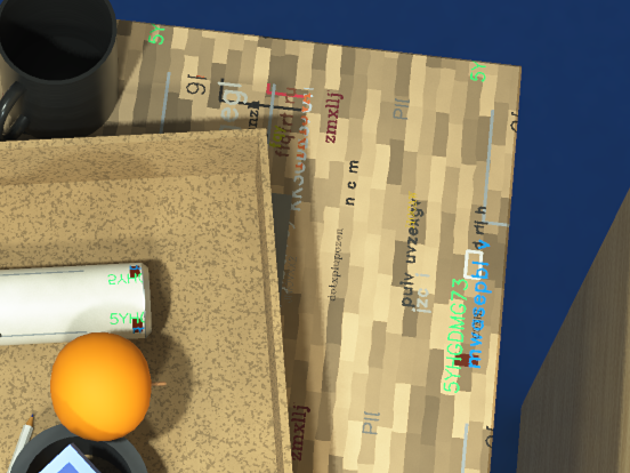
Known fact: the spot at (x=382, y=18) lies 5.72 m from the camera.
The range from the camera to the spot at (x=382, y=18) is 5.72 m.
